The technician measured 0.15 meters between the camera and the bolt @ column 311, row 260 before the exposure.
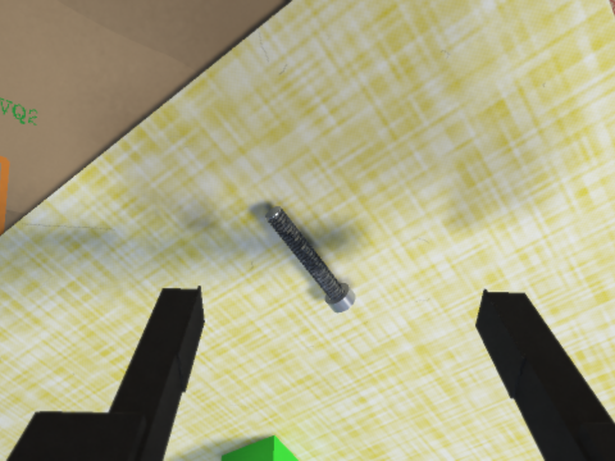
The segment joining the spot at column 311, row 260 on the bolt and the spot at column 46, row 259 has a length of 0.09 meters.
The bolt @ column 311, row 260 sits 0.15 meters from the camera.
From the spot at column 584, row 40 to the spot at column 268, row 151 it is 0.09 meters.
